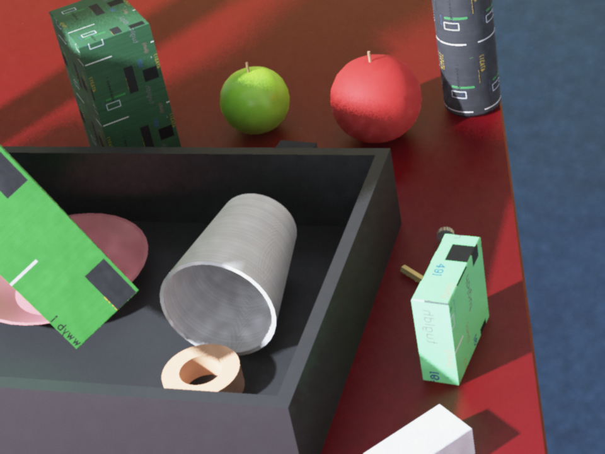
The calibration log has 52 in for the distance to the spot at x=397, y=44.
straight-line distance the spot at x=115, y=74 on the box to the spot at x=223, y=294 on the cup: 10 in
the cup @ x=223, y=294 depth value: 39 in
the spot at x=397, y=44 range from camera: 52 in
